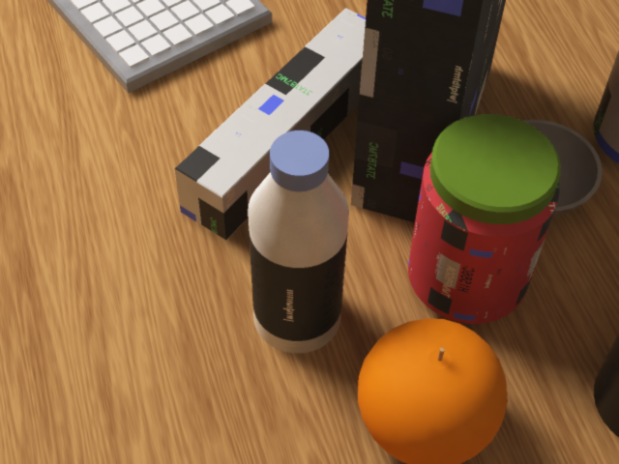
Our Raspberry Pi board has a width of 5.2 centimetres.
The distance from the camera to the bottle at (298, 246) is 54.1 centimetres.
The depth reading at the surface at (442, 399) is 53.4 centimetres.
